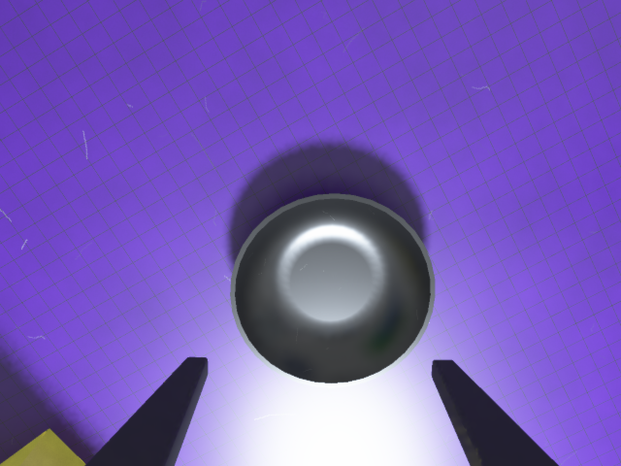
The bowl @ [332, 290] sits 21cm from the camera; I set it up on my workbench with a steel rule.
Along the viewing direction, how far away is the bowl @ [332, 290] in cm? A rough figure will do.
Based on your figure, 21cm.

